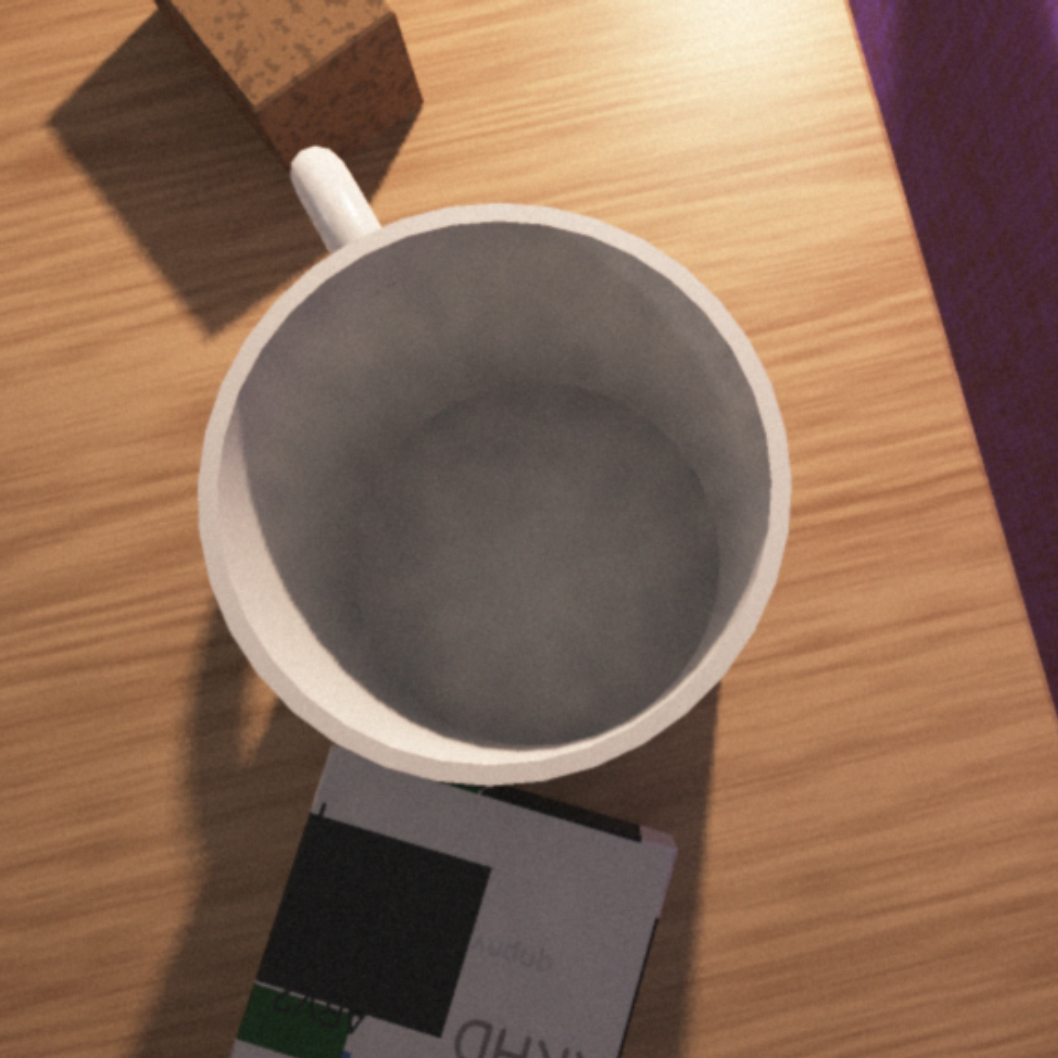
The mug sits 251 millimetres from the camera.
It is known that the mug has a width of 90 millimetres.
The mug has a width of 90 millimetres.
